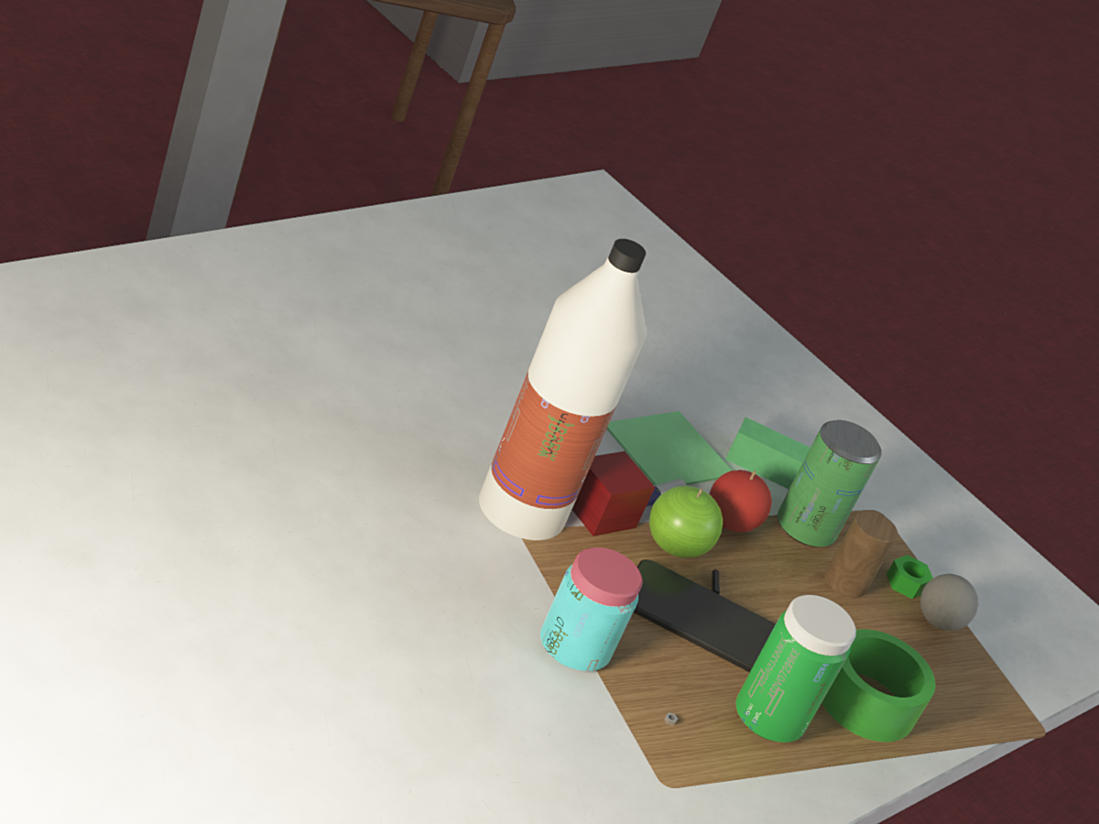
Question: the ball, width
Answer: 0.06 m

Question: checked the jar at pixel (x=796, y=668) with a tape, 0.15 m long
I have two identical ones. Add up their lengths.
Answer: 0.3 m

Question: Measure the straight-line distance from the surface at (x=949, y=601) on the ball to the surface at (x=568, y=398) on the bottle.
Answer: 0.5 m

